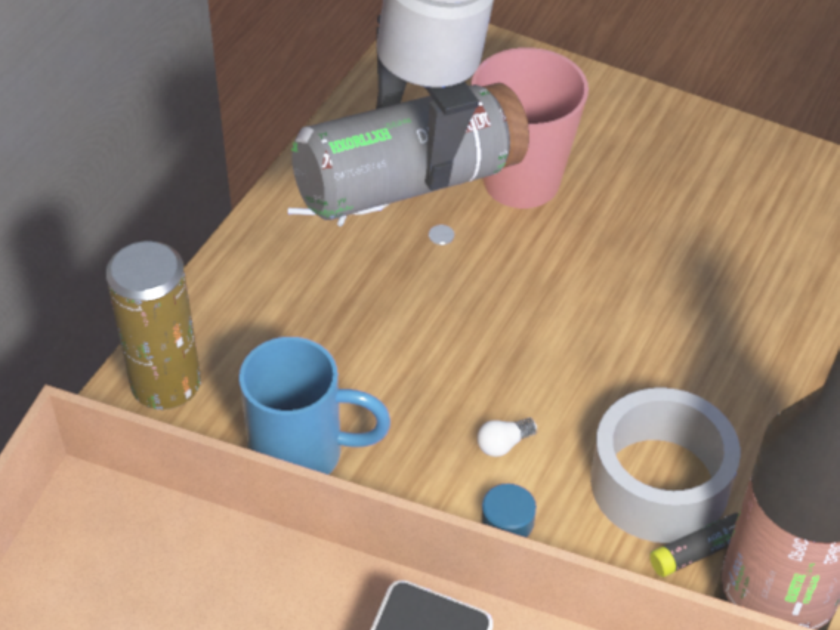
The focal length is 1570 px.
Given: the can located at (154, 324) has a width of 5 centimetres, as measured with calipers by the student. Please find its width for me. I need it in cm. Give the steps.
Actual size = 5.0 cm (from the question)
Answer: 5.0 cm
